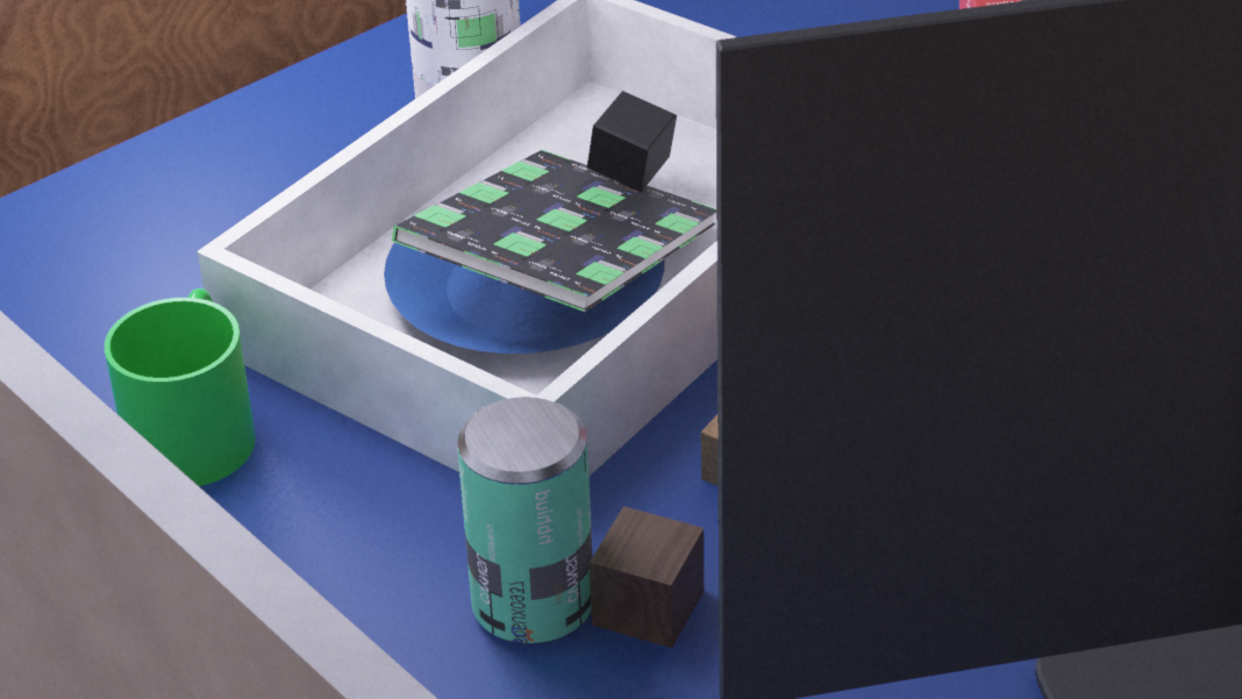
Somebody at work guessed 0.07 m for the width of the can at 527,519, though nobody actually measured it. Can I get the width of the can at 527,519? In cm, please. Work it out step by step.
Depth: about 125.0 cm
Edges: (464, 524), (589, 517)
Apparent size = sqrt((589 - 464)^2 + (524 - 517)^2) = 125 px
Focal length: about 2430 px
True size = depth * apparent size / focal length = 125.0 * 125 / 2430 = 6.4 cm
